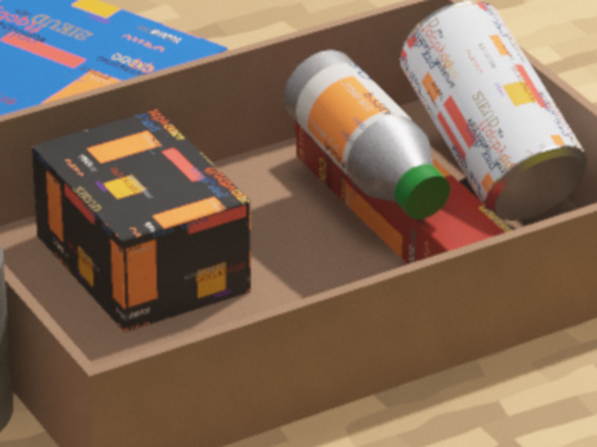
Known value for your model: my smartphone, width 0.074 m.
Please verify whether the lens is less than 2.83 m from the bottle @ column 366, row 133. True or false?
True.
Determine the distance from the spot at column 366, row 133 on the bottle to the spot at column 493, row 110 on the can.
0.07 m.
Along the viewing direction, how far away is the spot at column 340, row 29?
1.89 m.
